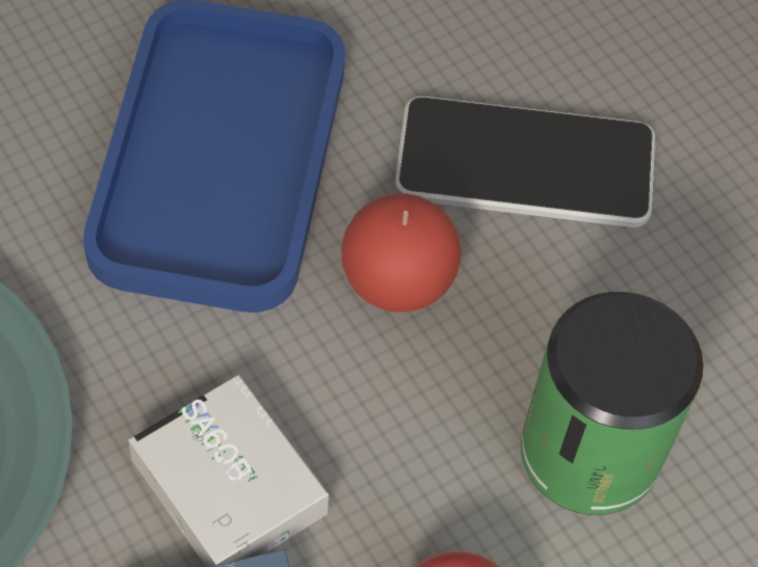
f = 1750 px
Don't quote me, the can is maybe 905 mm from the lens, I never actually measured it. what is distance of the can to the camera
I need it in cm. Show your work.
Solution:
Real span ≈ 7.1 cm
Edges: (539, 371), (676, 435)
Span in pixels = √((676 - 539)² + (435 - 371)²) = 151 px
Distance = focal length · real span / span in pixels = 1750 · 7.1 / 151 = 82.3 cm
